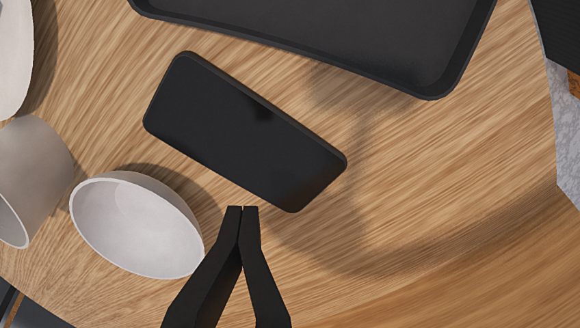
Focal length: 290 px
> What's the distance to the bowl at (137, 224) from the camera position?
255 millimetres
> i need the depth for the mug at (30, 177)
162 millimetres
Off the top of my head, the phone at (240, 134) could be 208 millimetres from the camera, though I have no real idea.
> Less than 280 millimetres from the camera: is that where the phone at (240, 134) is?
yes
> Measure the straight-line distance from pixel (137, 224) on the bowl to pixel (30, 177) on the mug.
117 millimetres
